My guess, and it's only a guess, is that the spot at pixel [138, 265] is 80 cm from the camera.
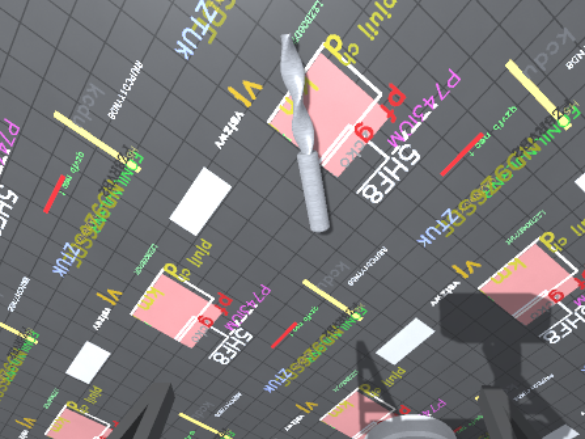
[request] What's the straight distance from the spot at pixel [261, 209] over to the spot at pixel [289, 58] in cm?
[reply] 9.7
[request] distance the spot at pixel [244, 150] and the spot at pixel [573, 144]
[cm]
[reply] 20.4
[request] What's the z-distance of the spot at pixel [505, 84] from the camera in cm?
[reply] 23.7
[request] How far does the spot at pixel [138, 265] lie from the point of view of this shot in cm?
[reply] 31.6
